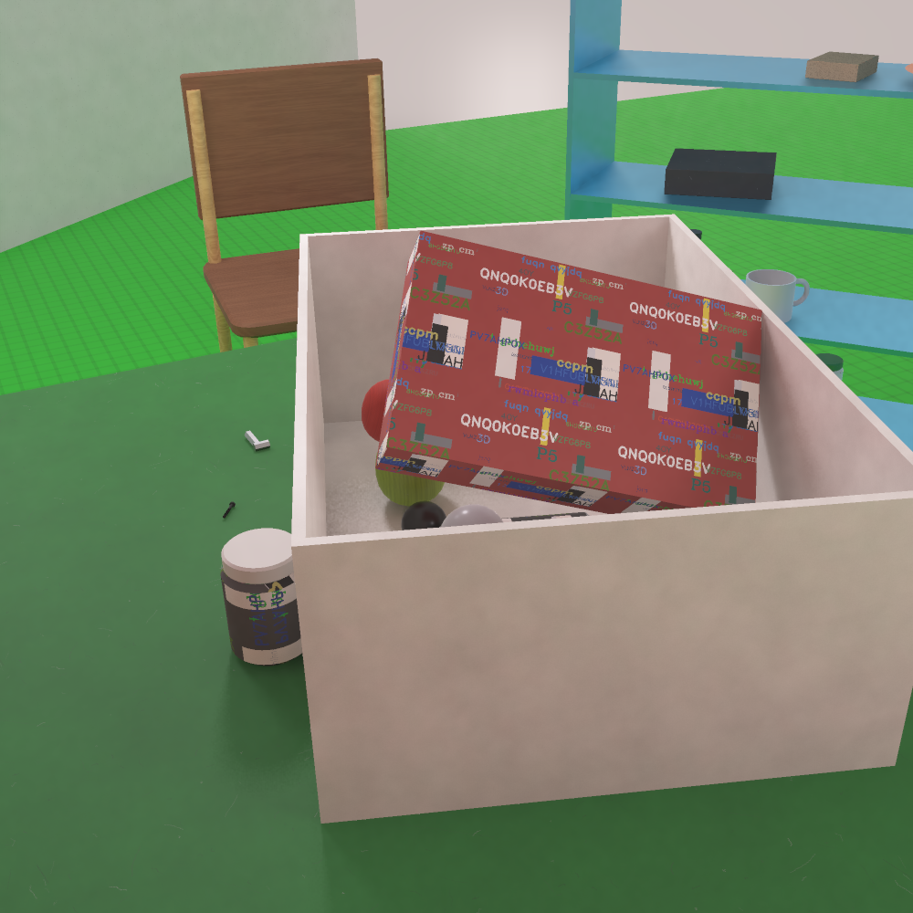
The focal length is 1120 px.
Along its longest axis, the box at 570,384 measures 303 mm.
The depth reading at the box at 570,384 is 886 mm.
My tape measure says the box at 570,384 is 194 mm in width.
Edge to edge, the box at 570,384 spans 194 mm.
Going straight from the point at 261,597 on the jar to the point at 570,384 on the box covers 291 mm.
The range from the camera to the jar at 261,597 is 854 mm.
